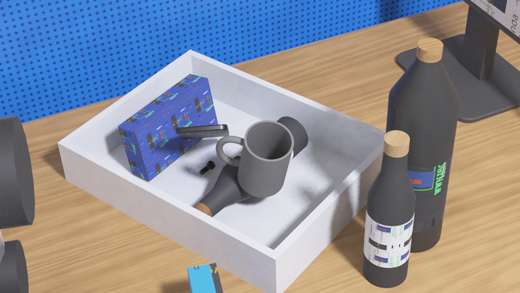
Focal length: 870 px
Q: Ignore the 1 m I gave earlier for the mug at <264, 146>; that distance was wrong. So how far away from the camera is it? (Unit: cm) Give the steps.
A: Physical size ≈ 9.9 cm
Edges: (237, 174), (291, 133)
Size in pixels = √((291 − 237)² + (174 − 133)²) = 68 px
Depth = focal length × physical size / size in pixels = 870 × 9.9 / 68 = 126.7 cm
